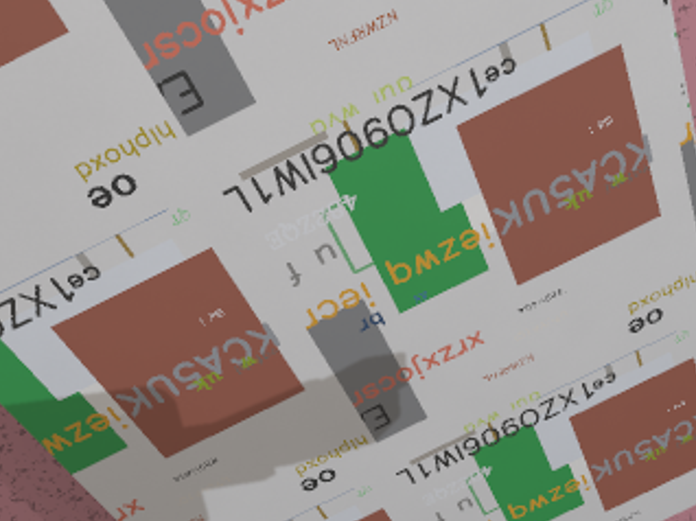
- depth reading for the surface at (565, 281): 20.5 cm
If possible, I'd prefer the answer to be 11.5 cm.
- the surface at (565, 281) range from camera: 20.5 cm
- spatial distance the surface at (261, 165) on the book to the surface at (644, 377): 11.4 cm
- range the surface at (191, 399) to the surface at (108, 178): 5.4 cm
